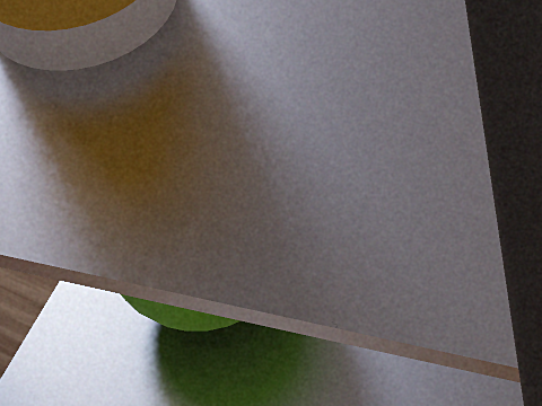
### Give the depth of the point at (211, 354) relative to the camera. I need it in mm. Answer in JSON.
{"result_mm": 754}

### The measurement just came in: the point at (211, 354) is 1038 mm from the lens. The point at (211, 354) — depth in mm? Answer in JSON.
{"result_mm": 1038}

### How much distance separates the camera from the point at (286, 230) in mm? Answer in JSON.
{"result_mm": 792}

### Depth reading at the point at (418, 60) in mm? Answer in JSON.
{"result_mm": 839}

